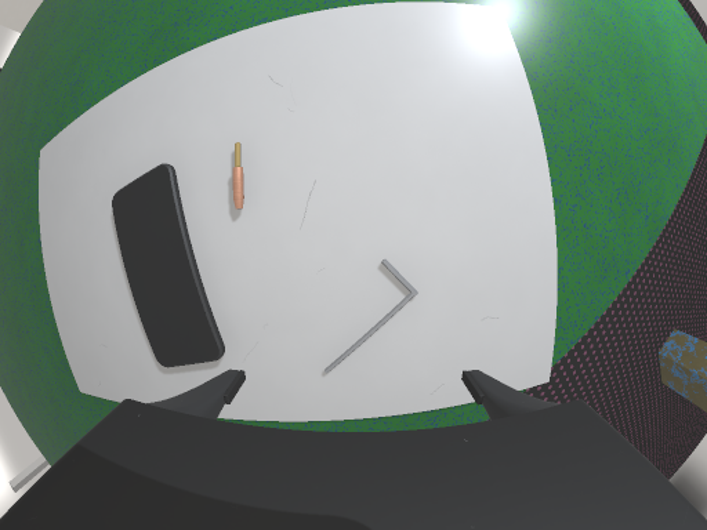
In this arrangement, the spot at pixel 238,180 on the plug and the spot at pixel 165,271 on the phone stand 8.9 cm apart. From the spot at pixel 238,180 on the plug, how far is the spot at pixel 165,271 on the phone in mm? 89 millimetres.
